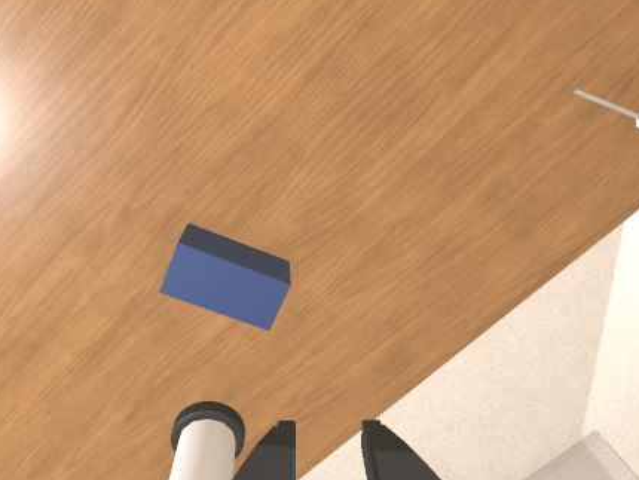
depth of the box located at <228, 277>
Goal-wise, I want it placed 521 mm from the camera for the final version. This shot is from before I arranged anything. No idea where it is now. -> 469 mm or so.
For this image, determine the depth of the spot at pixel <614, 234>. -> Approximately 1419 mm.
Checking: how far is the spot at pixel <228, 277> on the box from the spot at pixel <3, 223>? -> ~247 mm
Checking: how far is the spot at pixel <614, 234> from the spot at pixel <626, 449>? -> Straight line: 823 mm.
